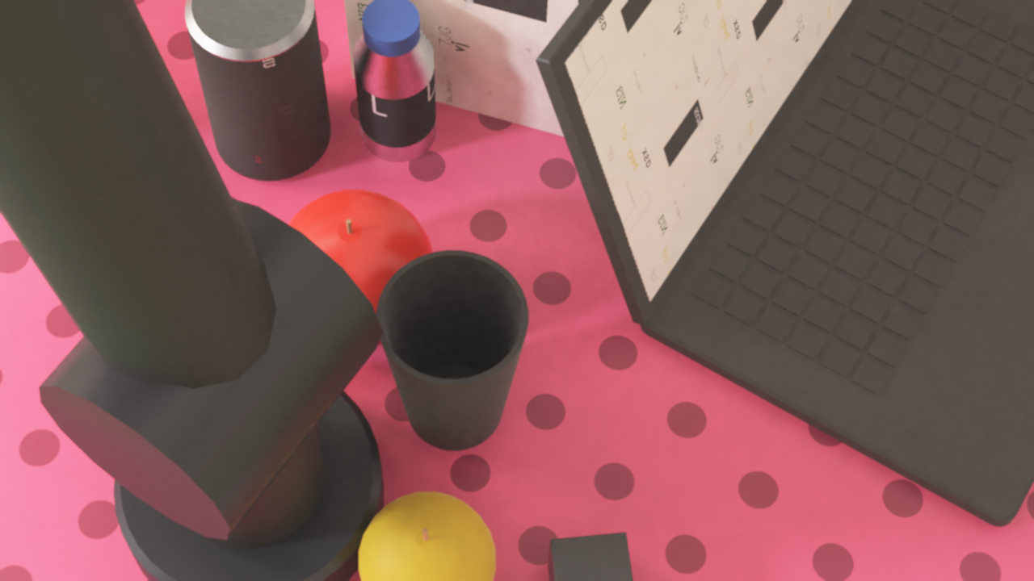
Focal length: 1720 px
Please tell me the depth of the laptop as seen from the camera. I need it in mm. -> Around 951mm.
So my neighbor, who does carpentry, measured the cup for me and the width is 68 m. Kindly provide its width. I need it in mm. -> About 68mm, going by the photo. Is 68 m a typo?
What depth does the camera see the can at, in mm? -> Around 881mm.
